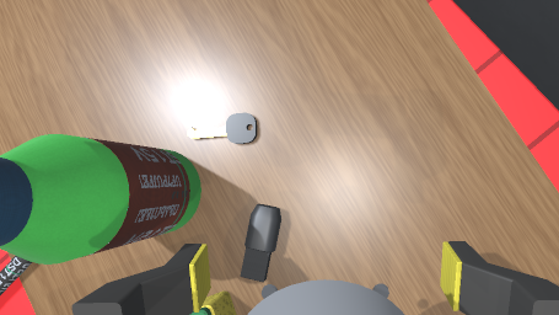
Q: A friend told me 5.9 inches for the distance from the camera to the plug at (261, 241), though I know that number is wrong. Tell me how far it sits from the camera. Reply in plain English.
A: The depth is 8.2 inches.
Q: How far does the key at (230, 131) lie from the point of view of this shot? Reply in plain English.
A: It's 8.9 inches away.
